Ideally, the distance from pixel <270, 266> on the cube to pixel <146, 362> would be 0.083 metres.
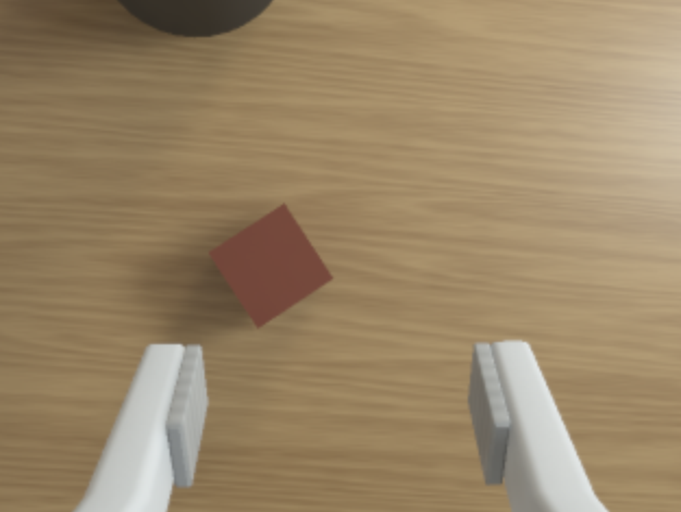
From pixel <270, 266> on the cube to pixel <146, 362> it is 0.122 metres.
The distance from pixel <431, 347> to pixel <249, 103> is 0.106 metres.
